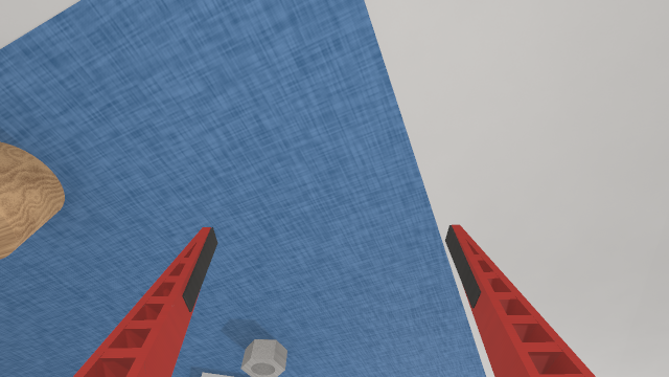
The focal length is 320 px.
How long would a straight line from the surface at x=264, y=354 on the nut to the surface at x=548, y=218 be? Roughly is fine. In the real scene, the surface at x=264, y=354 on the nut and the surface at x=548, y=218 are separated by 23 cm, point to point.
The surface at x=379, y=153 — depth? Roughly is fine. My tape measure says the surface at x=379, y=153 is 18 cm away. The scene depth at the surface at x=379, y=153 is 18 cm.
